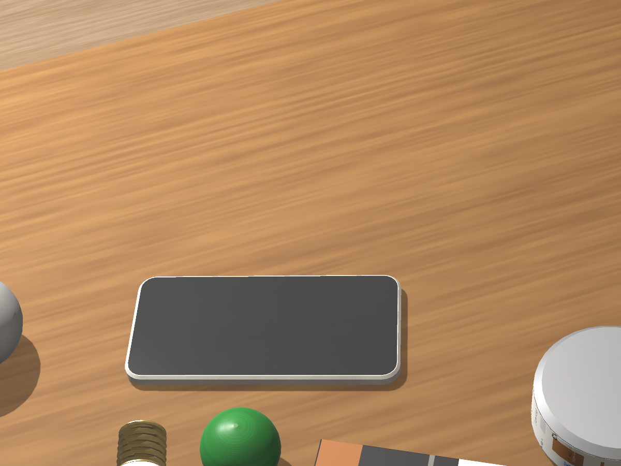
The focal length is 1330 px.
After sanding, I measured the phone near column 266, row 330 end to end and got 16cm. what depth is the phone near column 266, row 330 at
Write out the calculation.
True span = 16.0 cm (from the question)
Edges: (131, 329), (400, 329)
Span in pixels = 400 - 131 = 269 px
Depth = focal length × true span / span in pixels = 1330 × 16.0 / 269 = 79.1 cm
